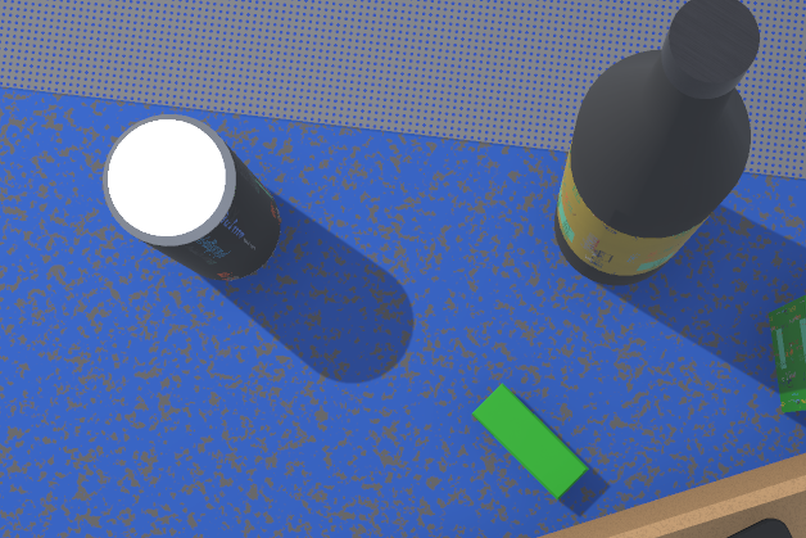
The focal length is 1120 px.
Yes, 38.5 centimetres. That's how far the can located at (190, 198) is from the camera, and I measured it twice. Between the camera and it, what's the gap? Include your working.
Distance = 38.5 cm (as stated)
No estimate is needed, so the answer is 38.5 cm.
